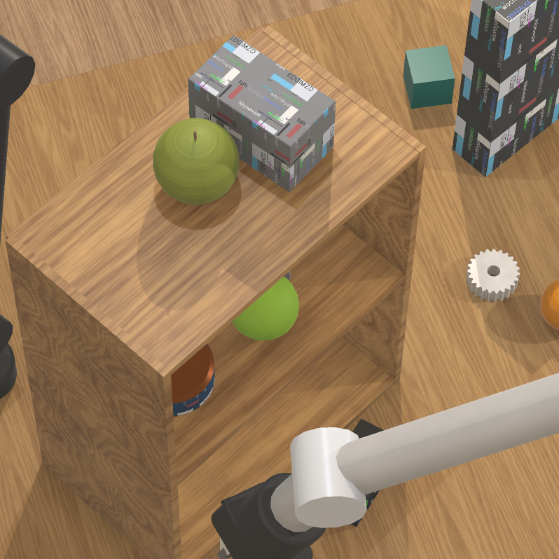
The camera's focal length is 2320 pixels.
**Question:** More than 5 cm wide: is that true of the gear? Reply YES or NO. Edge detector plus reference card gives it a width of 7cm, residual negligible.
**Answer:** YES

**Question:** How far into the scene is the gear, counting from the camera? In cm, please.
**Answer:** 319 cm

